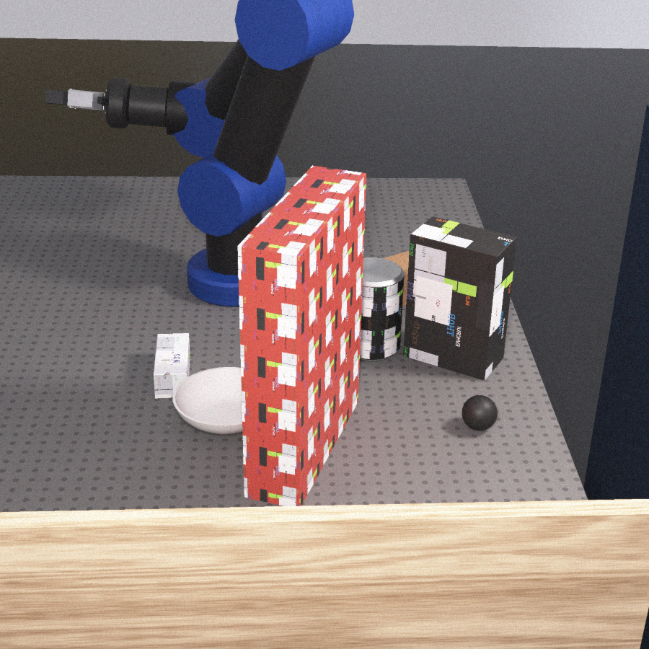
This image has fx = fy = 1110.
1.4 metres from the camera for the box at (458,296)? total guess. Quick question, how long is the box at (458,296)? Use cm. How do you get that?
Distance ≈ 132.4 cm
Edges: (448, 369), (465, 224)
Apparent size = √((465 − 448)² + (369 − 224)²) = 146 px
Actual size = distance × apparent size / focal length = 132.4 × 146 / 1110 = 17.4 cm
